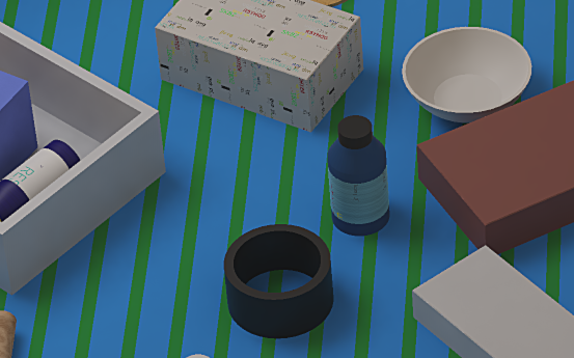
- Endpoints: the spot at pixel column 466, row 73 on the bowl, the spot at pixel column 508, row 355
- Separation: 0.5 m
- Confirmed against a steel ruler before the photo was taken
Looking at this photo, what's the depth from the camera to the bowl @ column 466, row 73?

4.2 m

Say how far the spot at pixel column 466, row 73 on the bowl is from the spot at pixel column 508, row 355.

0.5 m

